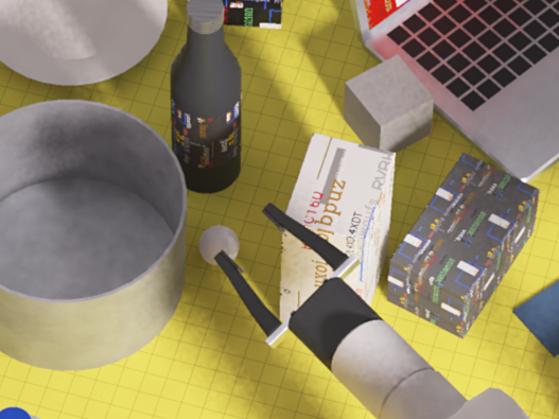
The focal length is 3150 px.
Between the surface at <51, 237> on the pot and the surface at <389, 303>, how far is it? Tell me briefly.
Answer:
Just about 30 cm.
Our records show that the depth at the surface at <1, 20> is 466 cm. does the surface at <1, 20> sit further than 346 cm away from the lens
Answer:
yes
